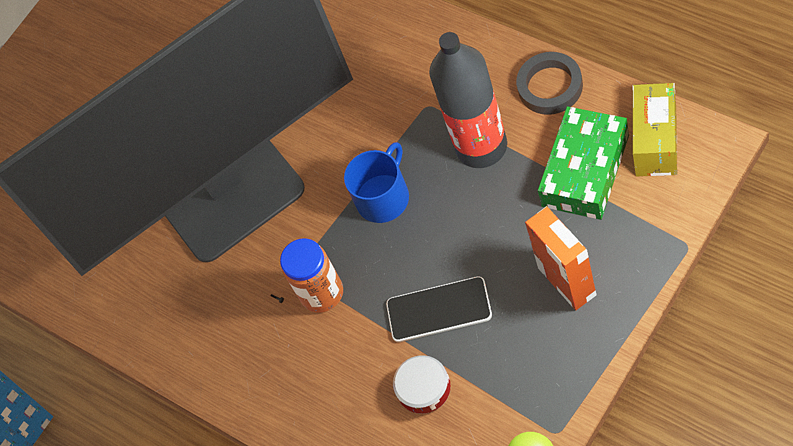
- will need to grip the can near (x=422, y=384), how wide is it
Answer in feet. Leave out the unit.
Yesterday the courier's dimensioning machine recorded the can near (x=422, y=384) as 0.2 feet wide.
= 0.2
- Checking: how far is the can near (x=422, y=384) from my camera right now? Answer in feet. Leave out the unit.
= 5.6
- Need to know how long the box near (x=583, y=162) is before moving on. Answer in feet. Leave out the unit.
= 0.4
